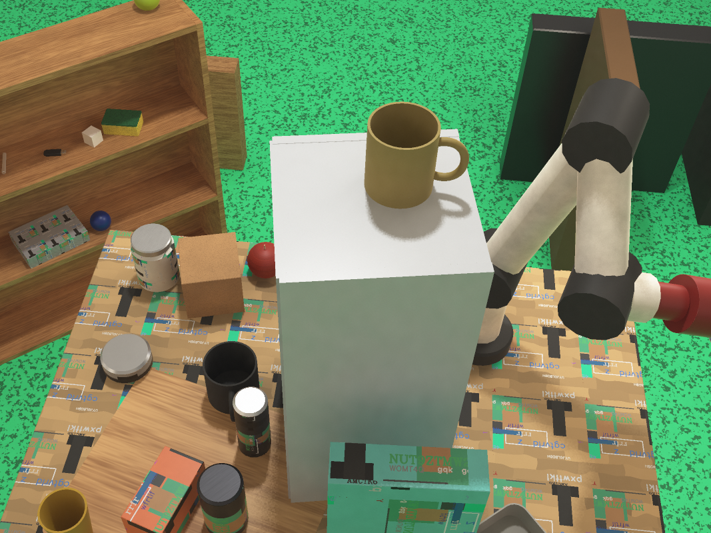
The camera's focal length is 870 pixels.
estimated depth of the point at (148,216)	242.2 centimeters
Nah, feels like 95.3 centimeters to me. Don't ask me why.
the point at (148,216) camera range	242.2 centimeters
